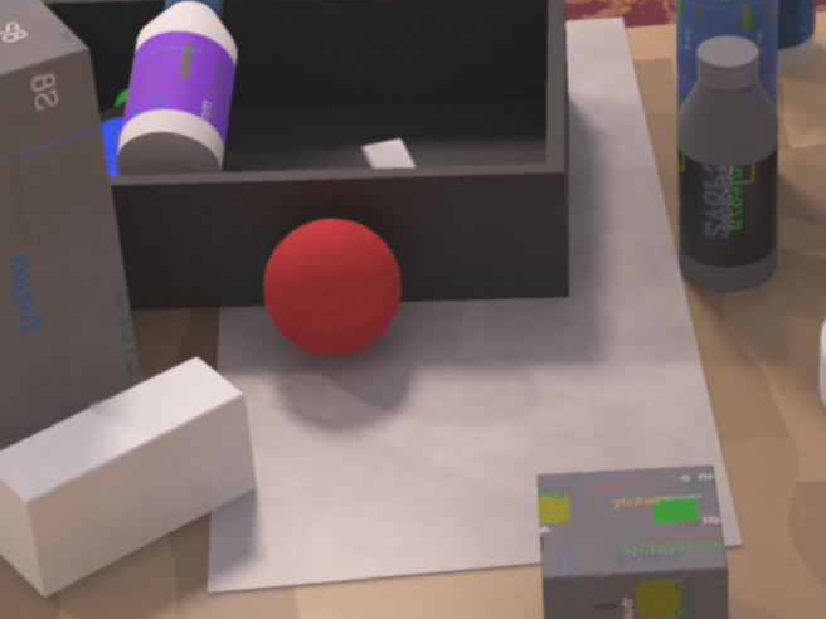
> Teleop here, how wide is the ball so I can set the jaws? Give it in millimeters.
65 millimetres
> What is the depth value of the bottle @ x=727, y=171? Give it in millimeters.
1234 millimetres
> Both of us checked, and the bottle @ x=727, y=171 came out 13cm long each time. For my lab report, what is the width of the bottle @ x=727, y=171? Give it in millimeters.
48 millimetres
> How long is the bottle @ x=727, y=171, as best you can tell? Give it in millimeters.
130 millimetres
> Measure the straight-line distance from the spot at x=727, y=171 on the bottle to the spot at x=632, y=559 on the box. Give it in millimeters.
281 millimetres
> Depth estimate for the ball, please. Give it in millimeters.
1178 millimetres
